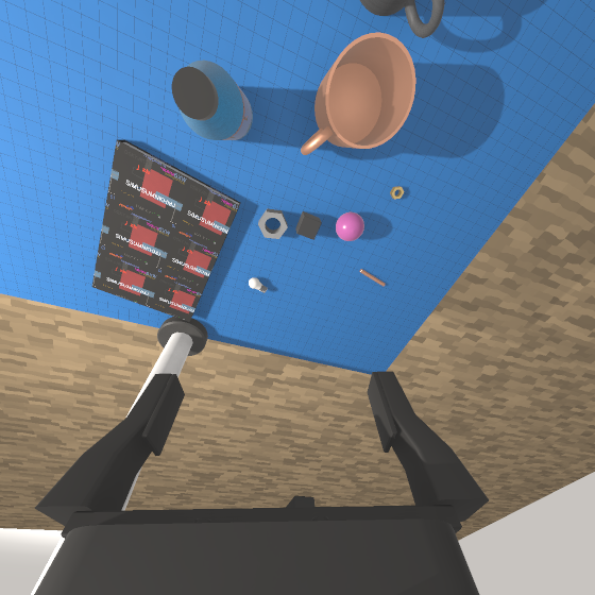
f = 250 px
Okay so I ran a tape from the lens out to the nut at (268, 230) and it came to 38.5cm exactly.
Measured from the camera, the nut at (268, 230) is 38.5cm away.
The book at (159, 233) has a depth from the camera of 36.9cm.
